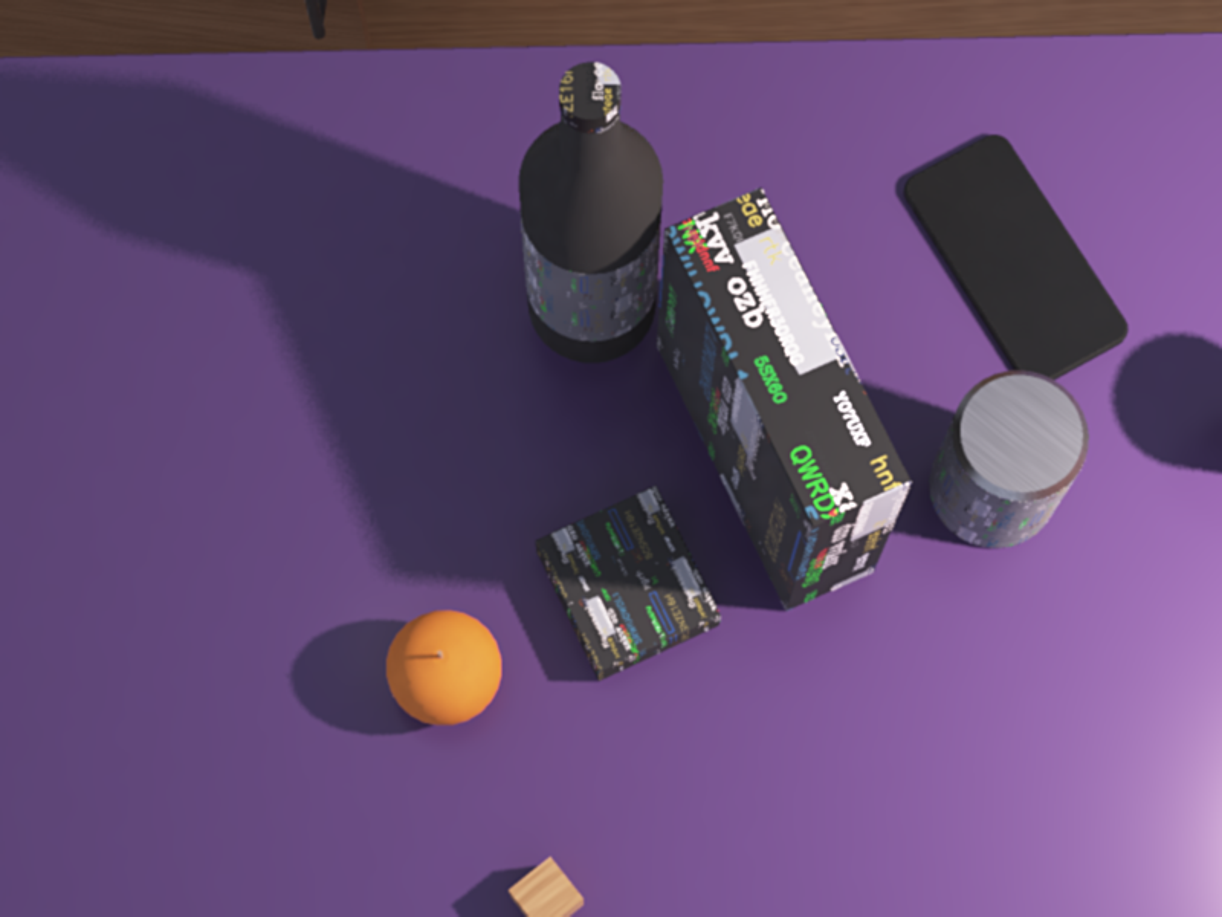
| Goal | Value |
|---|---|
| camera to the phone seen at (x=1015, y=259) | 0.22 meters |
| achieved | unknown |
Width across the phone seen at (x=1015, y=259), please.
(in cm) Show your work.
Depth ≈ 153.4 cm
Edges: (964, 292), (1065, 228)
Size in the image = sqrt((1065 - 964)^2 + (292 - 228)^2) = 120 px
Focal length ≈ 2590 px
Real size = depth * size in the image / focal length = 153.4 * 120 / 2590 = 7.1 cm
